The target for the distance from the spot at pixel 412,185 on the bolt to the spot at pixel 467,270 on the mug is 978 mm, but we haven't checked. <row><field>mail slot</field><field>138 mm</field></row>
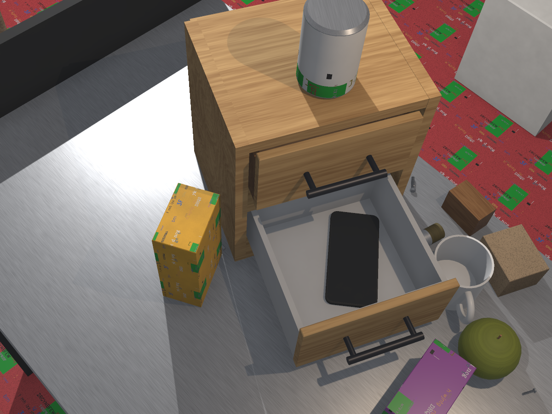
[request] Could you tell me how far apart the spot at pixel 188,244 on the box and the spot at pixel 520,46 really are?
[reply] Approximately 1693 mm.
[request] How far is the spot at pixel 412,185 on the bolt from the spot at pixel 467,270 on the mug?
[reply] Approximately 165 mm.
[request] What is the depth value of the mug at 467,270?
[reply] Approximately 1029 mm.
